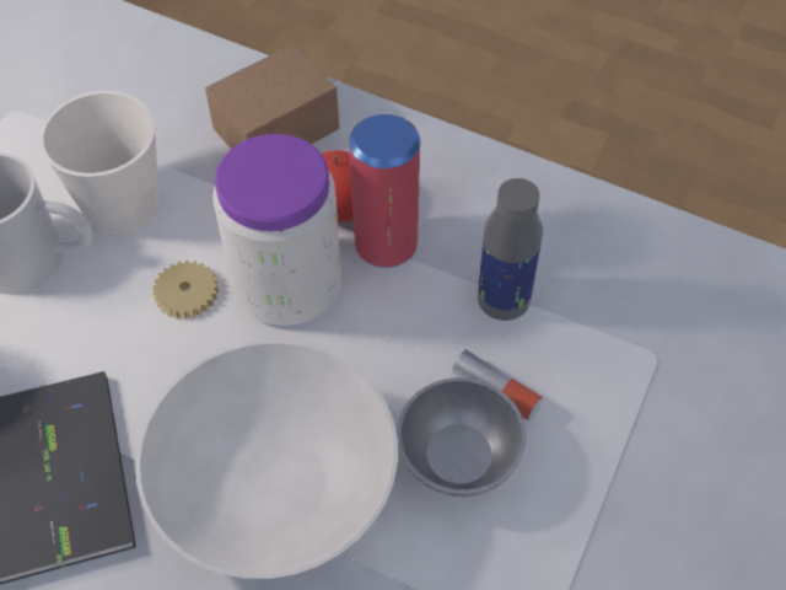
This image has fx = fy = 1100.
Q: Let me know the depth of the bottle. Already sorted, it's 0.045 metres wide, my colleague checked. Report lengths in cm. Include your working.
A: Actual span ≈ 4.5 cm, as given
Edges: (483, 245), (538, 252)
Span in the image = sqrt((538 - 483)^2 + (252 - 245)^2) = 55 px
Distance = focal length * actual span / span in the image = 1100 * 4.5 / 55 = 90.0 cm
